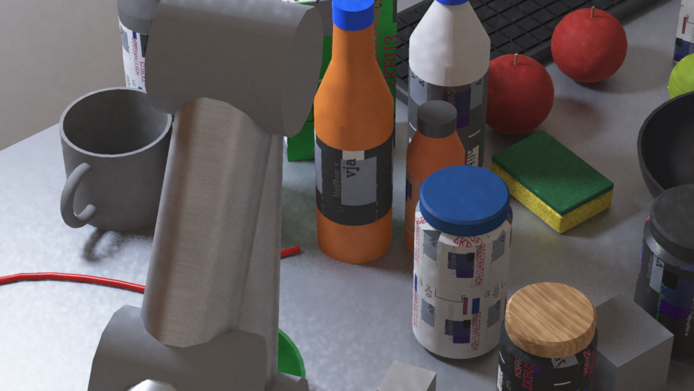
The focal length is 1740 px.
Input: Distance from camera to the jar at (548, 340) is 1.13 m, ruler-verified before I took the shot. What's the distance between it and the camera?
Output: 1.13 m.
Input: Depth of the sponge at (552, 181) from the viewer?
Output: Around 1.4 m.
